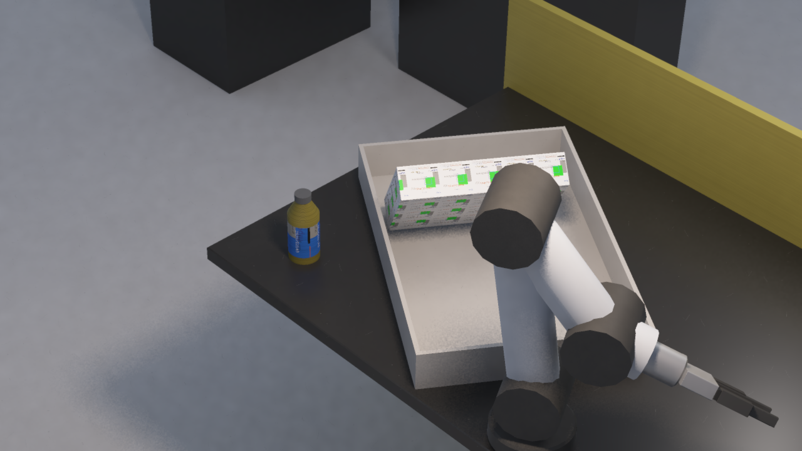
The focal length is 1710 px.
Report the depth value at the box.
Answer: Seen from the camera, the box lies at a depth of 2.94 meters.
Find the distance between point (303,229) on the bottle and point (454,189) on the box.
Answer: Point (303,229) on the bottle and point (454,189) on the box are 0.28 meters apart.
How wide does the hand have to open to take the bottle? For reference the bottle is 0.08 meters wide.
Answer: The span of the bottle from edge to edge is 0.08 meters.
